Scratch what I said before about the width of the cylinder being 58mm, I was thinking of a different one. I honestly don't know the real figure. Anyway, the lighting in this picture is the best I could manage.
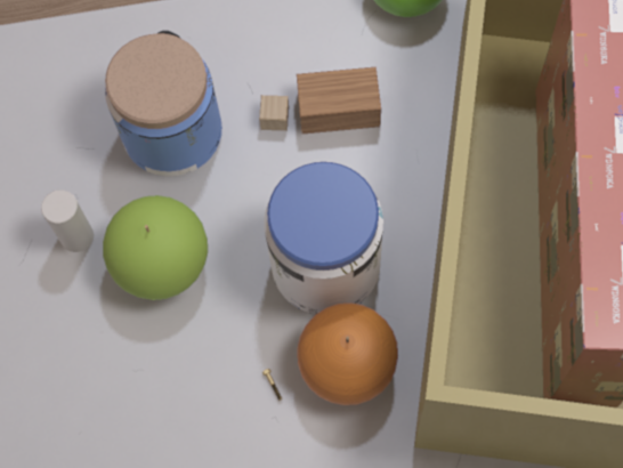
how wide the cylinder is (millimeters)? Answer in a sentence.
My estimate is 27mm.
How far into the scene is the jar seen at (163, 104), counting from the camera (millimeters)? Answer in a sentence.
I'd say 963mm.
